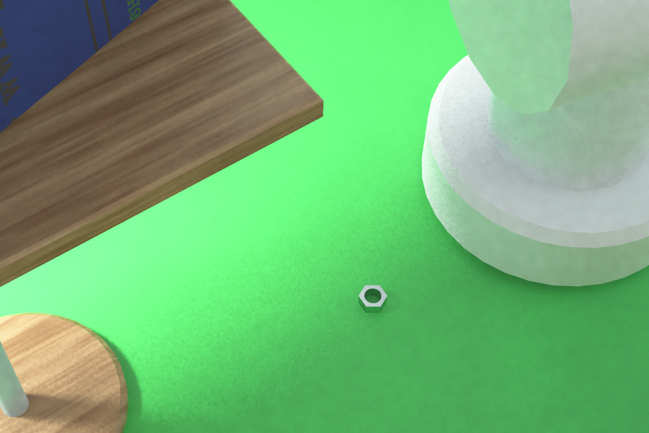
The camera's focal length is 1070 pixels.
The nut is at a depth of 42 centimetres.
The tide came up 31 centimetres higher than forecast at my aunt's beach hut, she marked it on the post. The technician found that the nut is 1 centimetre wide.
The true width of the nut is 1 centimetre.
